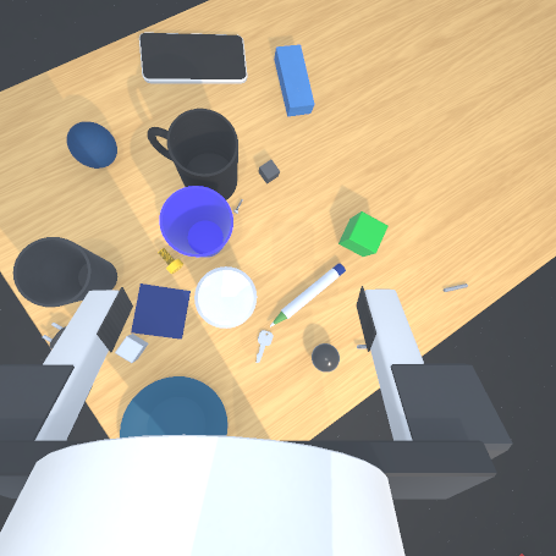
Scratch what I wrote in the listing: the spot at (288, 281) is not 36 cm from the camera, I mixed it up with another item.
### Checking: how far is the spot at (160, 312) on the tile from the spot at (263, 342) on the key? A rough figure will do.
15 cm

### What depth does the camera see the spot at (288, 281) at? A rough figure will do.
44 cm

